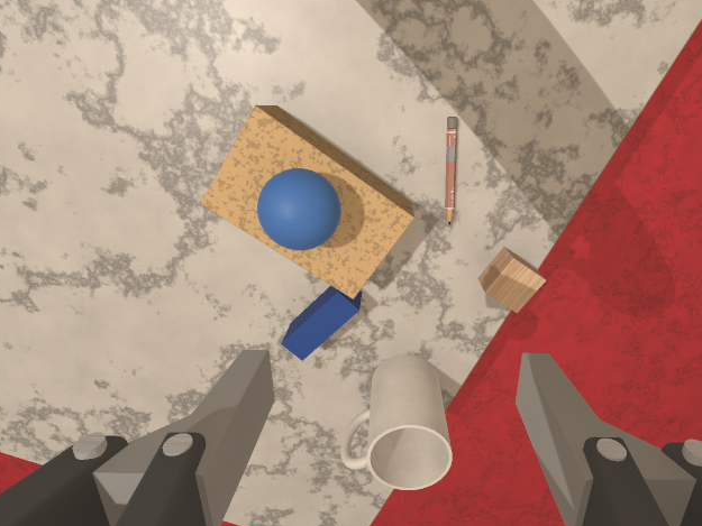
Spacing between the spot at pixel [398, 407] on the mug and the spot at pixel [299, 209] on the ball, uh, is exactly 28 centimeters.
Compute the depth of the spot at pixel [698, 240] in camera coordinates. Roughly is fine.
The depth is 146 centimeters.
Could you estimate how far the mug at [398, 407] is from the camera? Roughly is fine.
50 centimeters.
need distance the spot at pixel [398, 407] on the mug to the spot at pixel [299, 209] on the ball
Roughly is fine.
You said it's 28 centimeters.
